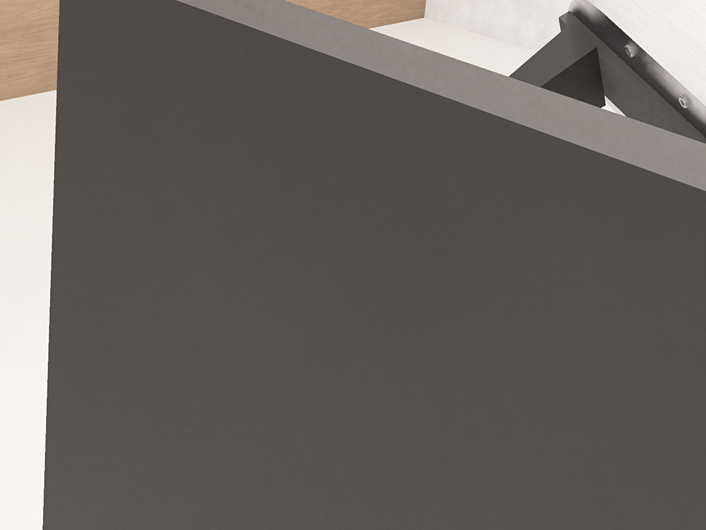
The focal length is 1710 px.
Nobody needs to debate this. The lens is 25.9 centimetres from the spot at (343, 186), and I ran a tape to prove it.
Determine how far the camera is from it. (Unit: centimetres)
25.9 cm
